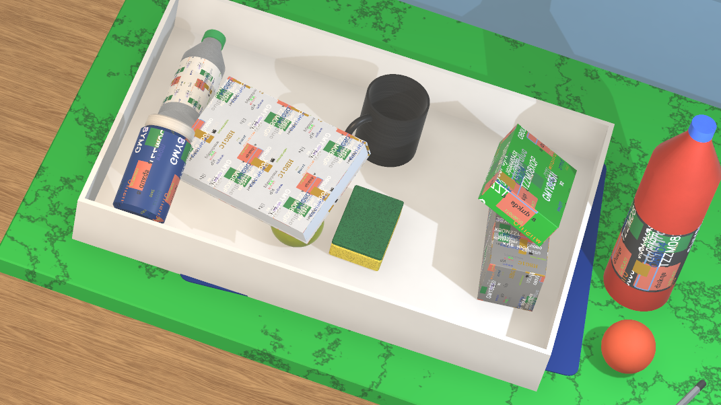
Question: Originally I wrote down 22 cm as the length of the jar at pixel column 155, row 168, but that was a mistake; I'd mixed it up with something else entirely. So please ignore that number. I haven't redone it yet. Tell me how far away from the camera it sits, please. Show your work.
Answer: Physical size ≈ 12.8 cm
Edge pixels: (137, 215), (173, 118)
Size in the image = √((173 − 137)² + (215 − 118)²) = 103 px
Focal length ≈ 2600 px
Depth = focal length × physical size ÷ size in the image = 2600 × 12.8 ÷ 103 = 323.1 cm
